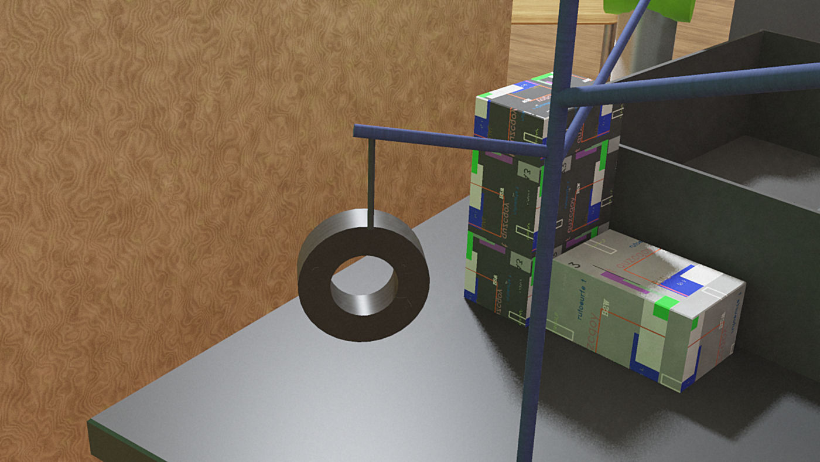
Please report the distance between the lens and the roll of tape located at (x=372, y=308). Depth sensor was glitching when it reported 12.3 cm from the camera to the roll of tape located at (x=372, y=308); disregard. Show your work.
Physical span: about 6.1 cm
Edge pixels: (297, 280), (428, 269)
Span in pixels = sqrt((428 - 297)^2 + (280 - 269)^2) = 131 px
Focal length: about 1050 px
Depth = focal length * physical span / span in pixels = 1050 * 6.1 / 131 = 48.9 cm
